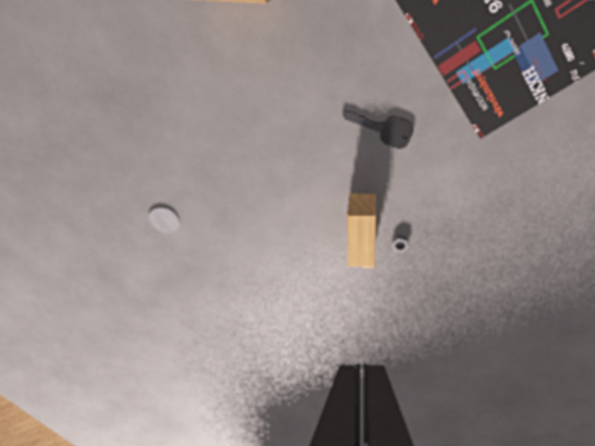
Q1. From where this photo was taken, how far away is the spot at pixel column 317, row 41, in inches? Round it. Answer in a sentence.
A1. The camera is separated from the spot at pixel column 317, row 41 by 12 inches.

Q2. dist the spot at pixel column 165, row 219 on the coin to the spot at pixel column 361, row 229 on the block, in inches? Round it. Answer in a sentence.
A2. The segment joining the spot at pixel column 165, row 219 on the coin and the spot at pixel column 361, row 229 on the block has a length of 7 inches.

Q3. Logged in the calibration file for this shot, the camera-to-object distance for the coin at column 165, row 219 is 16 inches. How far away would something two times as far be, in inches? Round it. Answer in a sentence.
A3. Going by the figure you gave, it's 32 inches.

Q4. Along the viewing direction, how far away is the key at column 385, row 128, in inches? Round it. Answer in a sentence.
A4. The key at column 385, row 128 is at a depth of 13 inches.

